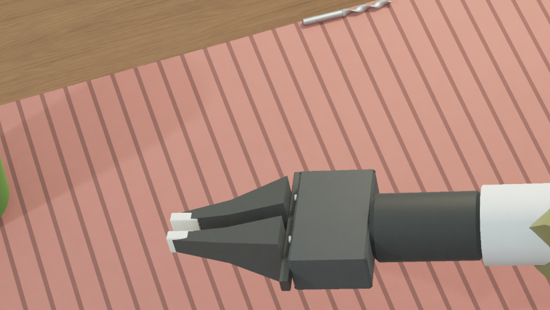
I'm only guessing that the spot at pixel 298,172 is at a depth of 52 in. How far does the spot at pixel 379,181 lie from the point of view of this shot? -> 50 in
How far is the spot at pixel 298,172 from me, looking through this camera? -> 44.6 in
